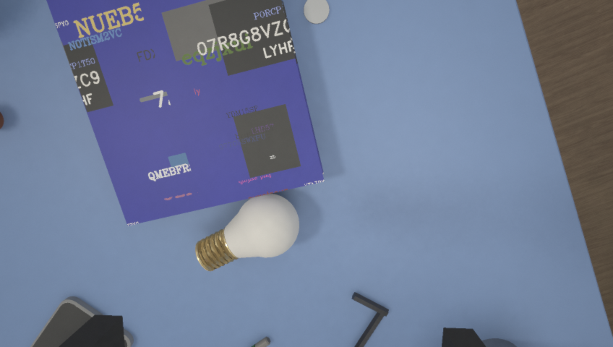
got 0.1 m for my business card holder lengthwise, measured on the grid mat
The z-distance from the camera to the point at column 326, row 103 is 0.25 m.
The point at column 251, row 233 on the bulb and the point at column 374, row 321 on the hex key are 0.14 m apart.
